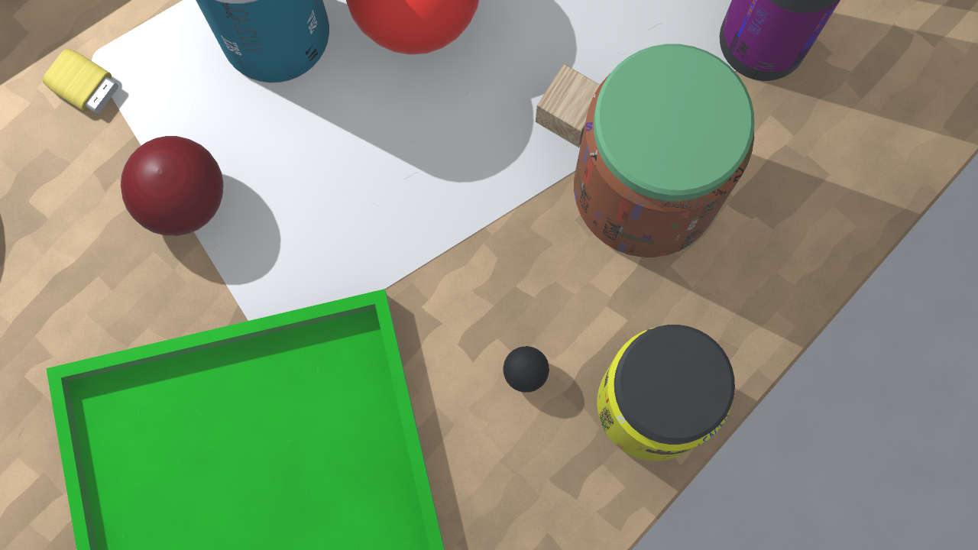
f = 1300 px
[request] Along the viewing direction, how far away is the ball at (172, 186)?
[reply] About 0.71 metres from the camera.
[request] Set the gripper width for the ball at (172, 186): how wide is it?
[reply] About 0.05 metres across.
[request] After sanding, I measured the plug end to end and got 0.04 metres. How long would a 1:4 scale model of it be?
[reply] It works out to 0.01 metres.
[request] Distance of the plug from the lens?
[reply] Depth: 0.77 metres.
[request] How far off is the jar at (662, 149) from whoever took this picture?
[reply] That's 0.64 metres.
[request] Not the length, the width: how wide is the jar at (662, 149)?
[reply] 0.08 metres wide.
